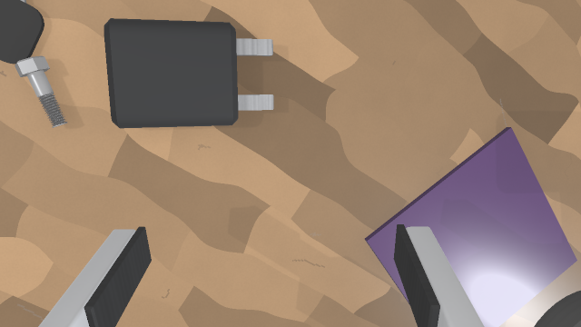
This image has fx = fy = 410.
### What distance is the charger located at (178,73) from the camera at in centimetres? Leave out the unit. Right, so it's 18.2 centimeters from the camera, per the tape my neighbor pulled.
18.2

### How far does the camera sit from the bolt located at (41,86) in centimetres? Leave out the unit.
18

